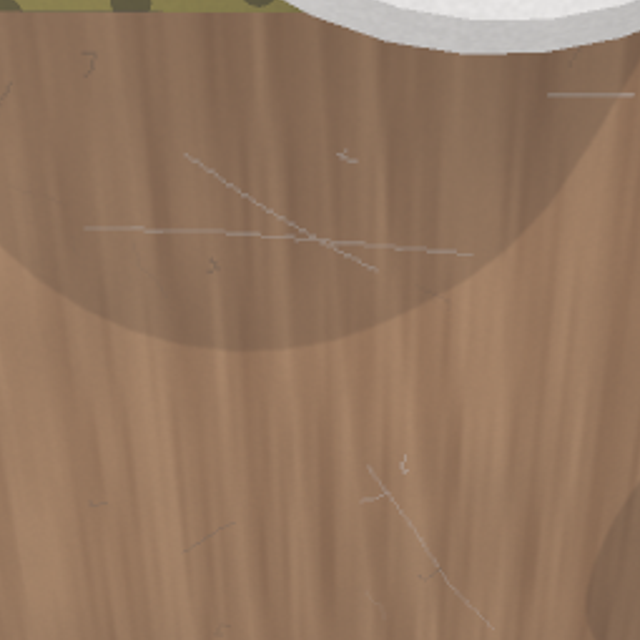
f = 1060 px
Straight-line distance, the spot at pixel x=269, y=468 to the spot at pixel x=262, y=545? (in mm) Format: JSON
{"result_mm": 15}
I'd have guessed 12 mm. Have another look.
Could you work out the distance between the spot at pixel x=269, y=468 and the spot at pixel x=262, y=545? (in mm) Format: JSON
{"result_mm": 15}
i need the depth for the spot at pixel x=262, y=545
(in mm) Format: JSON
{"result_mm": 165}
